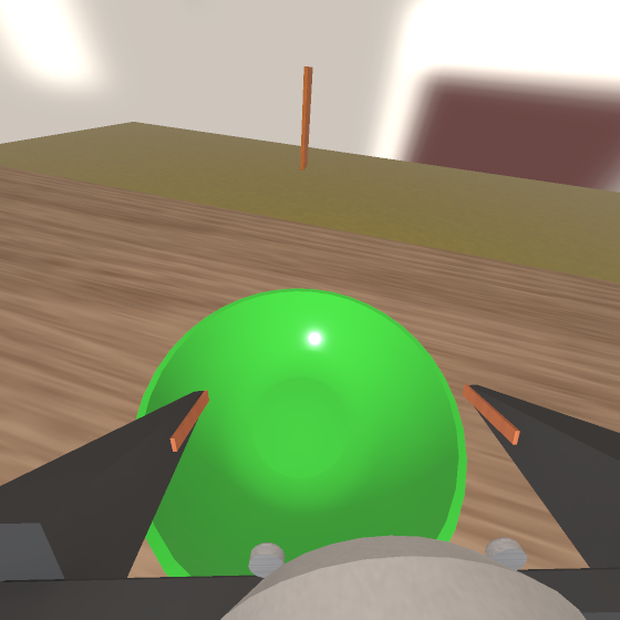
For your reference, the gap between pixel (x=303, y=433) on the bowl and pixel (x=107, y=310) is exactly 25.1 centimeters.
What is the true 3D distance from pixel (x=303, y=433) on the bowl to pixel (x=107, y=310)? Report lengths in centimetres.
25.1 centimeters

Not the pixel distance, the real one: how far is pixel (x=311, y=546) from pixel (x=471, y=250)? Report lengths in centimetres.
about 310.6 centimeters

